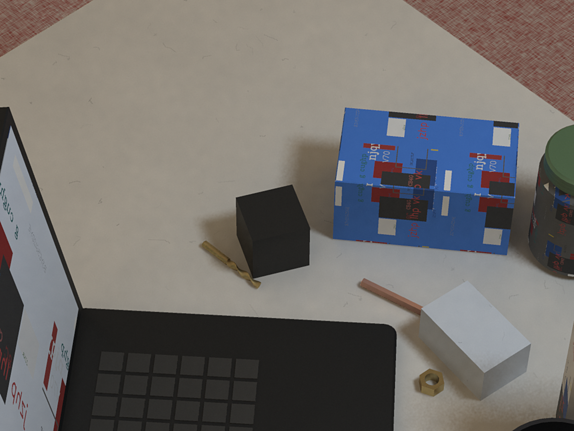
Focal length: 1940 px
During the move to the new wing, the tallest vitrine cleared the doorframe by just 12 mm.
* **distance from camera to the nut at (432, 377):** 1362 mm.
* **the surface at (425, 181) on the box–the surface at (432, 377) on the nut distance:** 142 mm.
